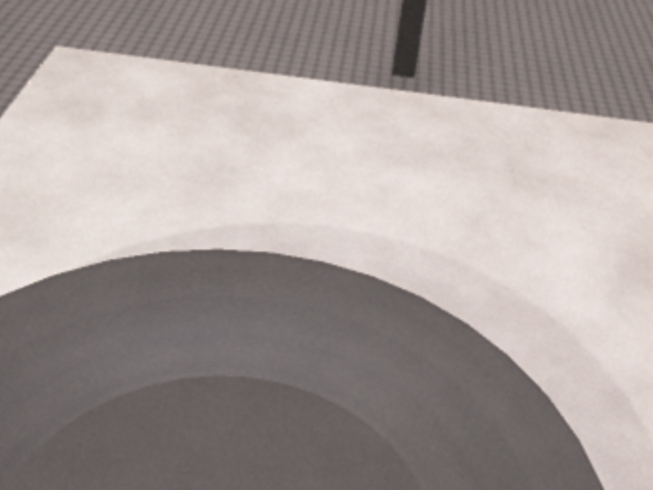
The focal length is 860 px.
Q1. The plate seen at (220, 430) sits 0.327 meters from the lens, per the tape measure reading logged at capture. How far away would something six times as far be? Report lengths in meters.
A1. 1.962

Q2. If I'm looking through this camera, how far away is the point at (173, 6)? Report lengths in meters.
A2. 2.813

